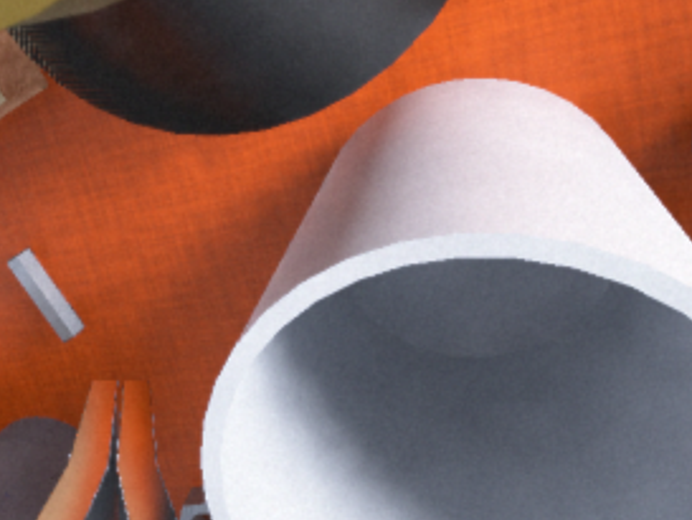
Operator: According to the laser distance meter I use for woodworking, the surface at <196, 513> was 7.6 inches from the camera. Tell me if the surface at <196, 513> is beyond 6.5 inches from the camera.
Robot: Yes.
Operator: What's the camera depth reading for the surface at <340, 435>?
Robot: Approximately 5.2 inches.
